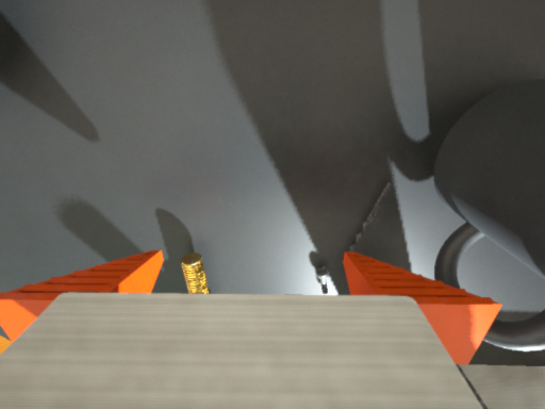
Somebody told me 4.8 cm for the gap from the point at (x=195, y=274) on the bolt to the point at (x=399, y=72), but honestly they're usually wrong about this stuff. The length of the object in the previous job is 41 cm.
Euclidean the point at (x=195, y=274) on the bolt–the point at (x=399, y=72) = 14.6 cm
